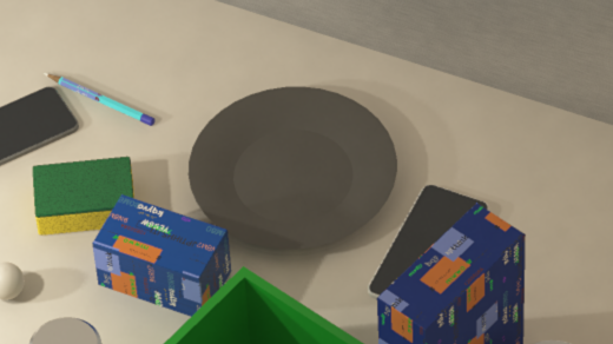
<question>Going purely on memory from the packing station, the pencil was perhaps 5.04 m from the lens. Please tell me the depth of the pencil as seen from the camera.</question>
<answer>3.86 m</answer>
